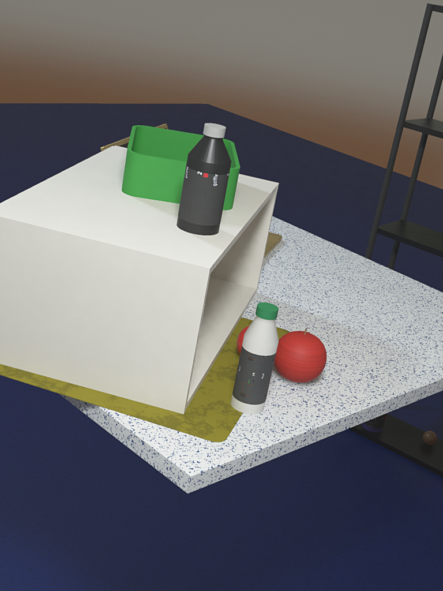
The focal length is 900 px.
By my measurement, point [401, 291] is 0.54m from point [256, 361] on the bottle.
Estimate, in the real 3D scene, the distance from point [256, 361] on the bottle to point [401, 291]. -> 0.54m.
